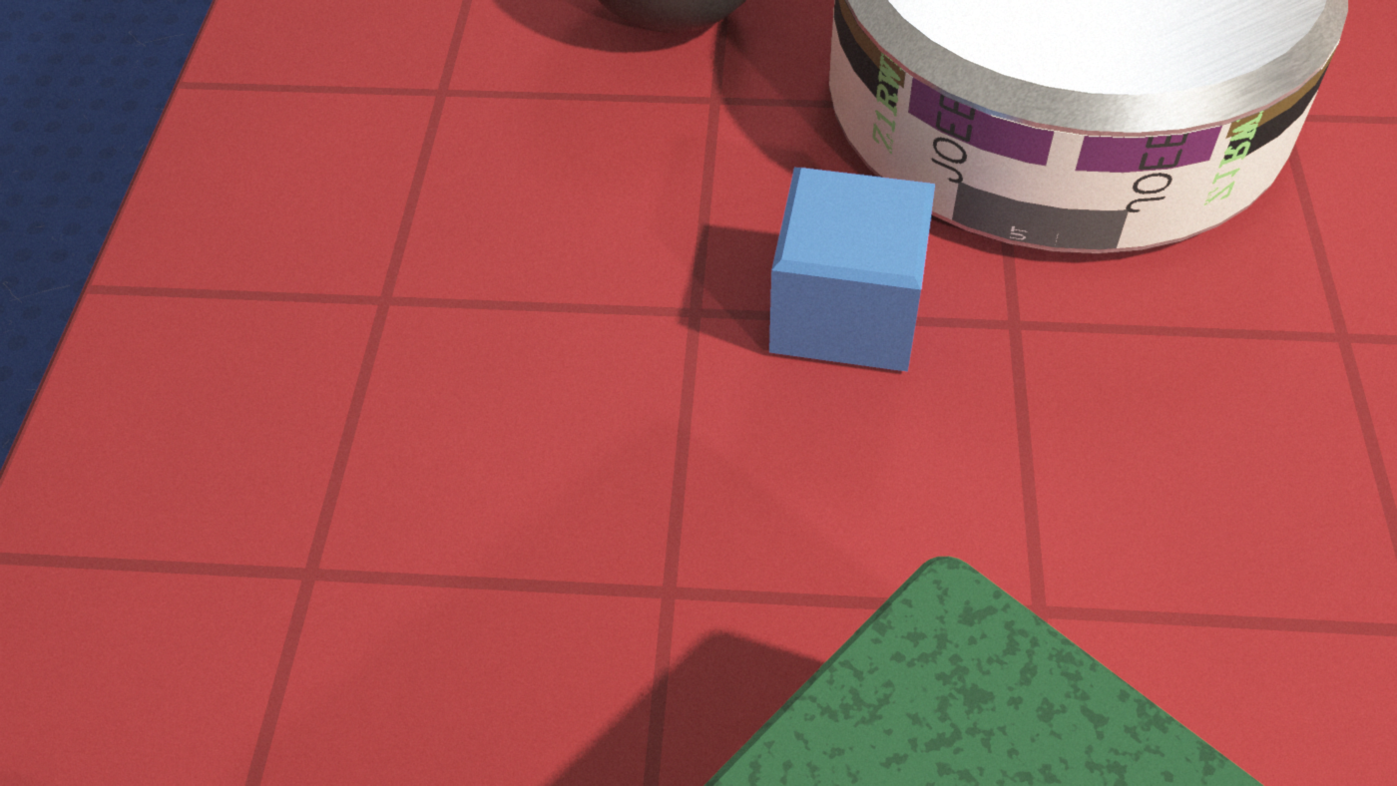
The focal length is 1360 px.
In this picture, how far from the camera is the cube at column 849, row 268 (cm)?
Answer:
20.3
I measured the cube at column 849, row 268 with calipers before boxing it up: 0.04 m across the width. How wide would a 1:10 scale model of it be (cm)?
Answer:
0.4
